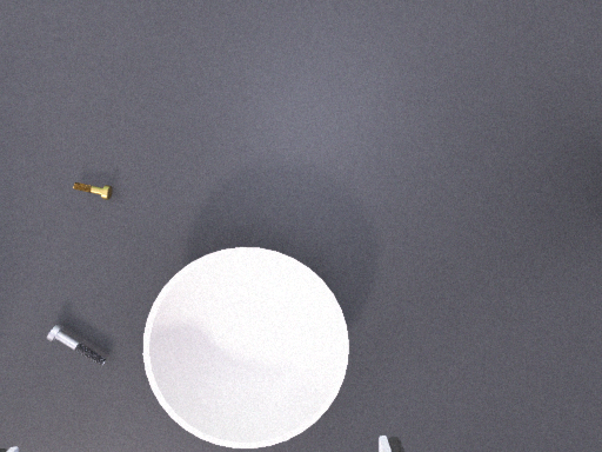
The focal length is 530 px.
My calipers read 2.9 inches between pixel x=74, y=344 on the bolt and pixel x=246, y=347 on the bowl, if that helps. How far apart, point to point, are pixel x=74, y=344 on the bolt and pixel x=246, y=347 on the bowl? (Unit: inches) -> 2.9 inches
